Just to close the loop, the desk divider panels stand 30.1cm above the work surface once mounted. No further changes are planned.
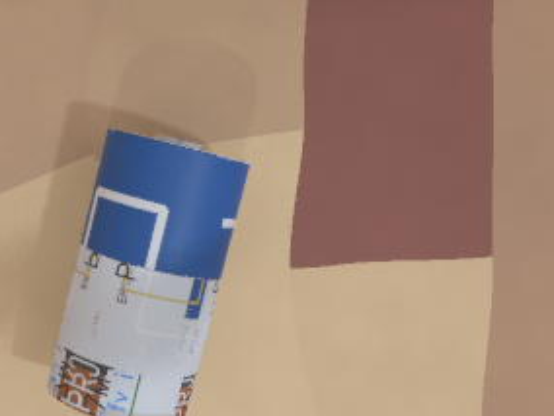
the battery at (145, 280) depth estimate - 17.9cm.
